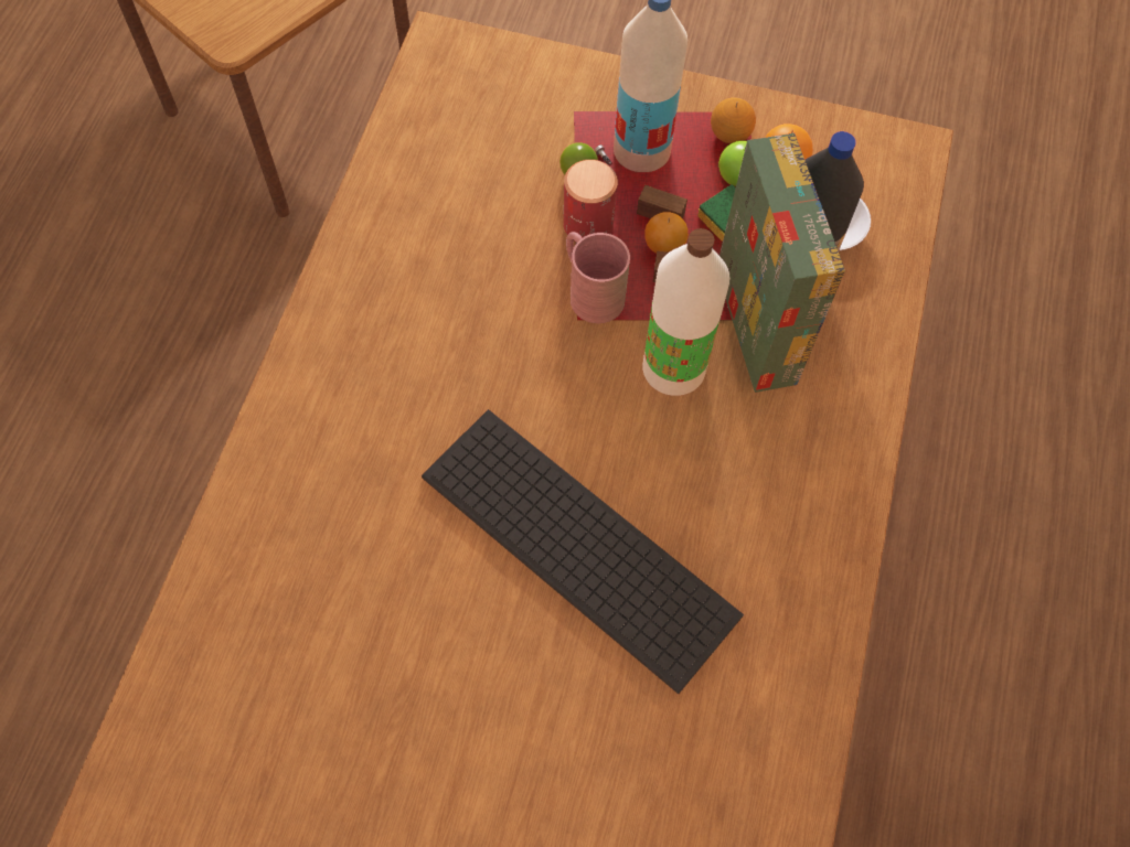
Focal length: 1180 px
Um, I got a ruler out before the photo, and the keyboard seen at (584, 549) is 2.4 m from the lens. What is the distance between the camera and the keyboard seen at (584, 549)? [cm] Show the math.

Distance = 240.0 cm (your figure)
No estimate is needed, so the answer is 240.0 cm.
